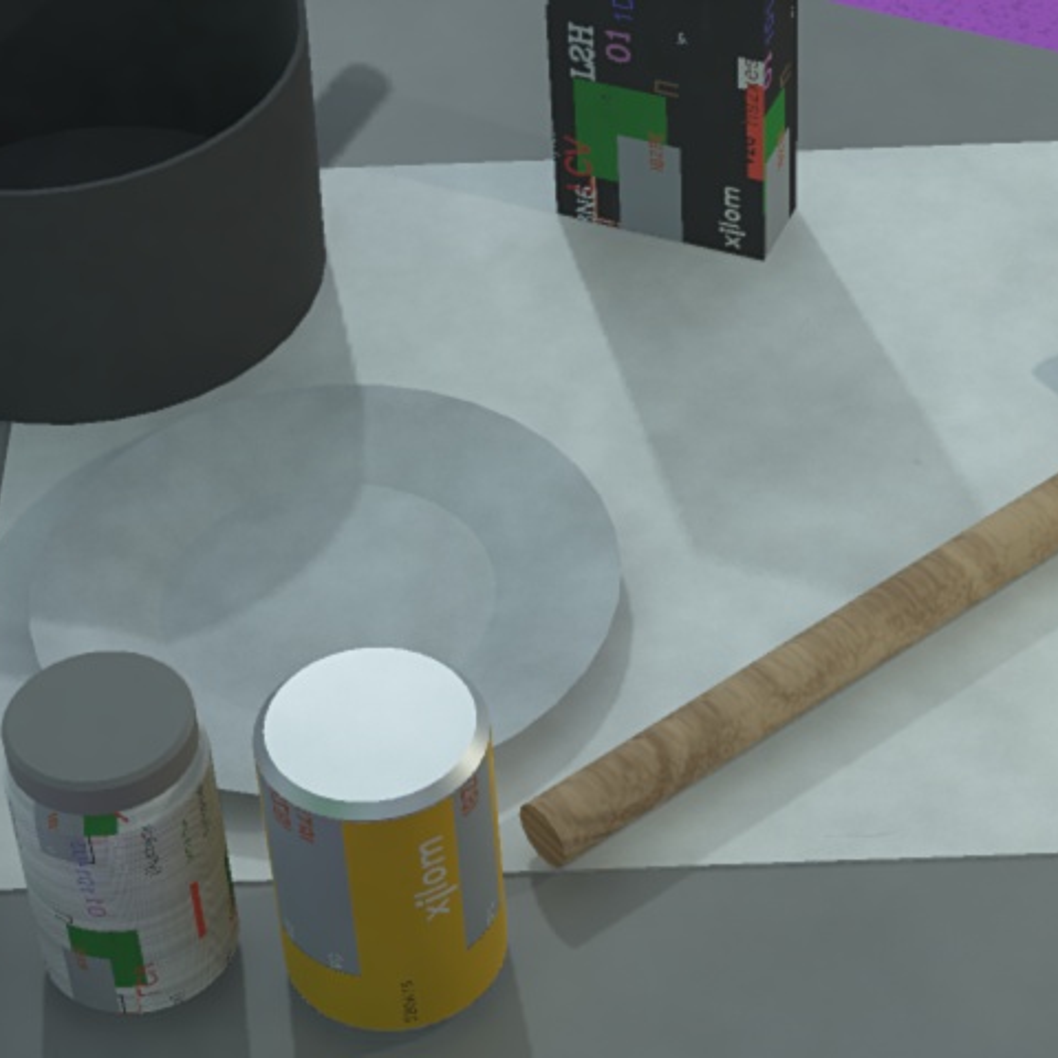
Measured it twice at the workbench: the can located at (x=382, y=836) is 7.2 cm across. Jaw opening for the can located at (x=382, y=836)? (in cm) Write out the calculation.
Actual size ≈ 7.2 cm, as given
So the width is 7.2 cm.
